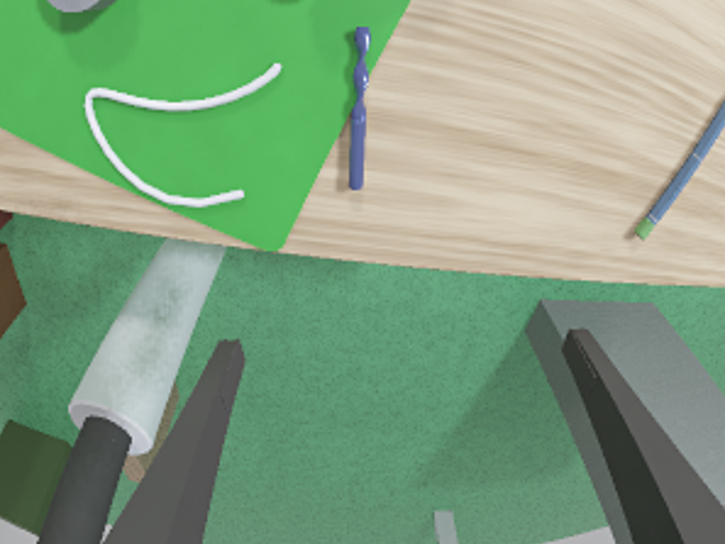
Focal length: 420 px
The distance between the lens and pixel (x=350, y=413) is 1866 millimeters.
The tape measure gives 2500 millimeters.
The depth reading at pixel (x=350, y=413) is 2500 millimeters.
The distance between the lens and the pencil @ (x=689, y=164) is 279 millimeters.
